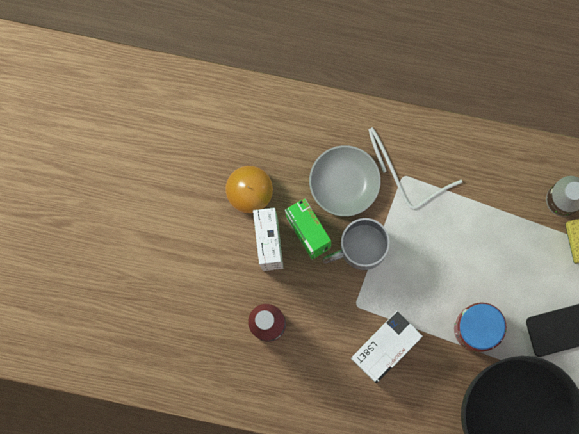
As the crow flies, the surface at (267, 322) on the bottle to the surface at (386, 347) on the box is 0.25 m.
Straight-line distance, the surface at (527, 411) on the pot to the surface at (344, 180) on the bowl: 0.5 m.
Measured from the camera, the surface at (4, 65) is 3.44 m away.
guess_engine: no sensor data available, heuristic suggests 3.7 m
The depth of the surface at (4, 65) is 3.44 m.
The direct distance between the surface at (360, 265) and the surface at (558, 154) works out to 0.41 m.
